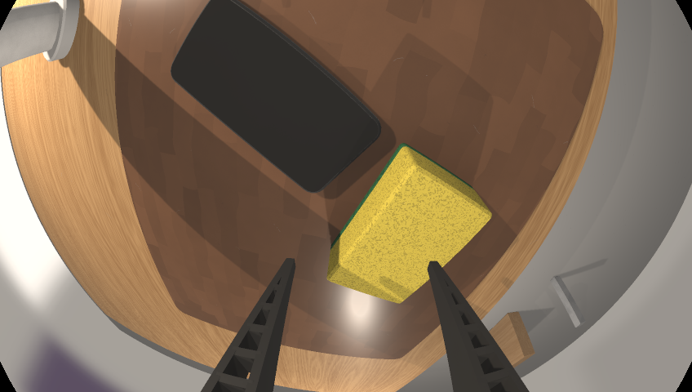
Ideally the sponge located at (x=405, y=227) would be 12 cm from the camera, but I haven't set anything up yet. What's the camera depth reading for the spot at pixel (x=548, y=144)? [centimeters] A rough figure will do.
about 15 cm
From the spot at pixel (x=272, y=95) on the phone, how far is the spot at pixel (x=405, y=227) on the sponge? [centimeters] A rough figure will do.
about 12 cm
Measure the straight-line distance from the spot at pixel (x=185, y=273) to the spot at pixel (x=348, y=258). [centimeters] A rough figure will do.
about 24 cm
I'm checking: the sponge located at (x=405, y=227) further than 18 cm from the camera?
no
